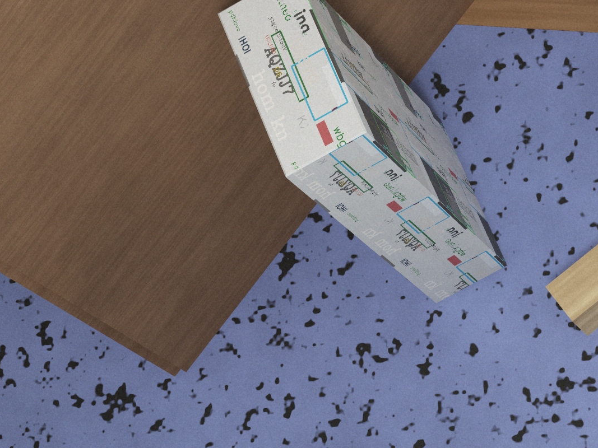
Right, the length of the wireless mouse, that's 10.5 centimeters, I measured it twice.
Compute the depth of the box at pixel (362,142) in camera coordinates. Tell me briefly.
Approximately 100.8 centimeters.
